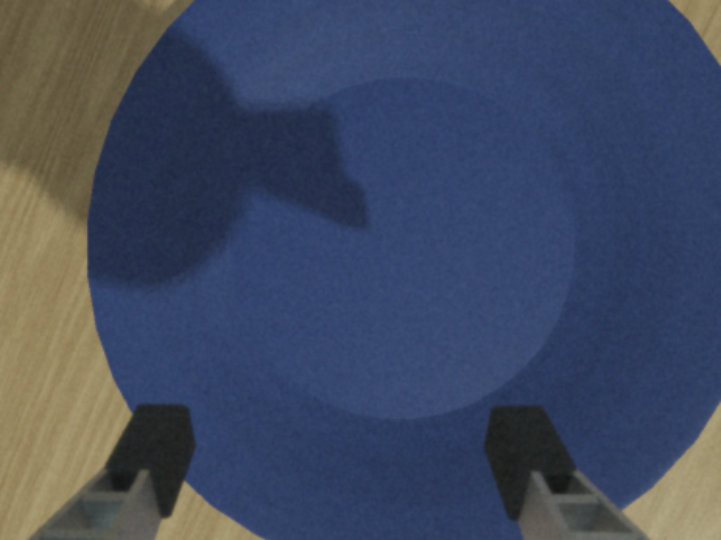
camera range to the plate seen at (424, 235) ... 18.7 centimeters
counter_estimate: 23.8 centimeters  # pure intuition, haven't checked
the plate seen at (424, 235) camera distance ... 18.7 centimeters
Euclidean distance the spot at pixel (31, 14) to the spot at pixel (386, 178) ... 17.1 centimeters
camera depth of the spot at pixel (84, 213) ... 20.6 centimeters
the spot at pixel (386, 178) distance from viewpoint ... 19 centimeters
